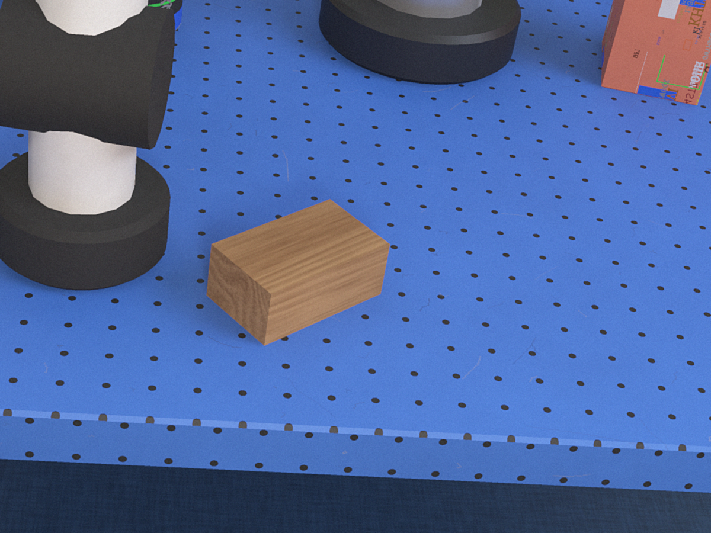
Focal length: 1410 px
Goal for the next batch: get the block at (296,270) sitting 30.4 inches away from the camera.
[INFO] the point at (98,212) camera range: 26.6 inches
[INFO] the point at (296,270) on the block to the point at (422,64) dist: 10.4 inches
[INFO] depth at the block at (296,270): 26.3 inches
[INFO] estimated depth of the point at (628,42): 35.7 inches
